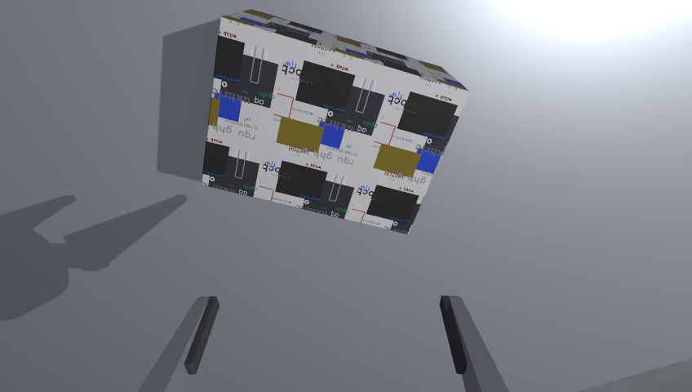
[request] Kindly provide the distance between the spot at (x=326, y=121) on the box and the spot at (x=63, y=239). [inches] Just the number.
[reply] 12.1
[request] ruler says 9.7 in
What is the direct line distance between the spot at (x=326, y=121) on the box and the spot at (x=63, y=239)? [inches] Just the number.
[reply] 9.7
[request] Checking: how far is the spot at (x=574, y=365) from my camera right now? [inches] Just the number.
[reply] 14.3
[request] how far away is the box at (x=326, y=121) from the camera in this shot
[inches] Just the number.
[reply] 7.3
